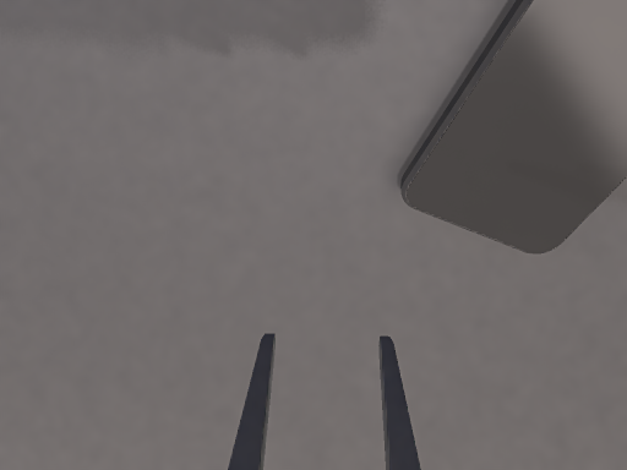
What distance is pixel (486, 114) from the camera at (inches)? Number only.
7.3
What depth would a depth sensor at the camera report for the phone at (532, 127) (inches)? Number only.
7.3
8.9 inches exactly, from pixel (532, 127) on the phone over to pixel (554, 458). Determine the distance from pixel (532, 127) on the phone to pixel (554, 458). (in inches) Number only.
8.9
